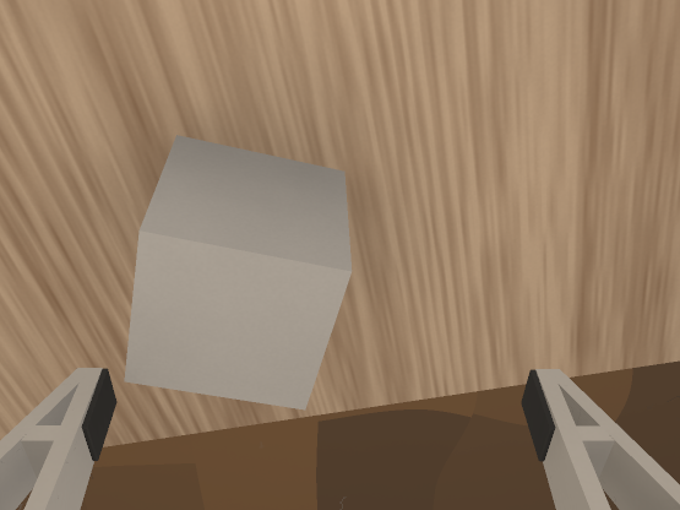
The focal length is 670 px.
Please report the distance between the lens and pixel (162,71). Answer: 5.5 in.
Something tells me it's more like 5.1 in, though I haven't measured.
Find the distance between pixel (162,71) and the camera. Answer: 5.5 in.
